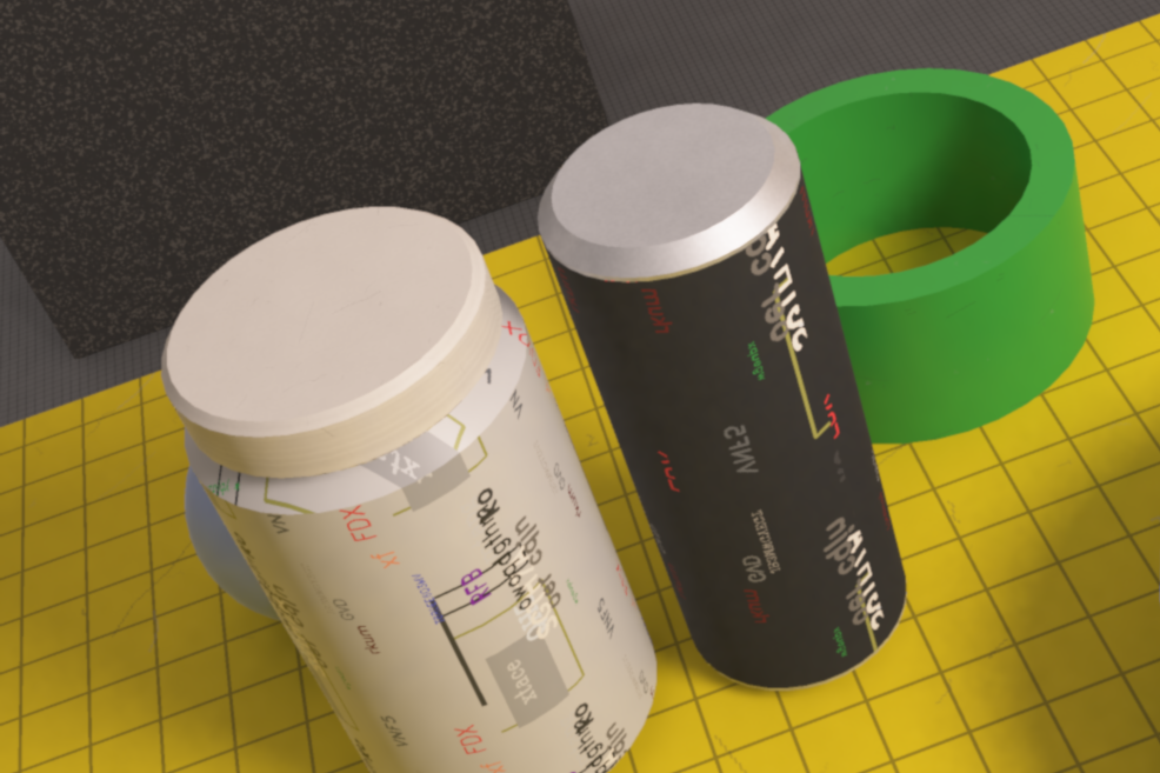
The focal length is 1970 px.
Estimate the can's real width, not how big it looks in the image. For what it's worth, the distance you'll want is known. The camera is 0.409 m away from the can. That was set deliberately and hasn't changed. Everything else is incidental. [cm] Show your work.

Depth = 40.9 cm, as given
Edge pixels: (612, 429), (852, 367)
Apparent span = sqrt((852 - 612)^2 + (429 - 367)^2) = 248 px
Real span = depth * apparent span / focal length = 40.9 * 248 / 1970 = 5.1 cm
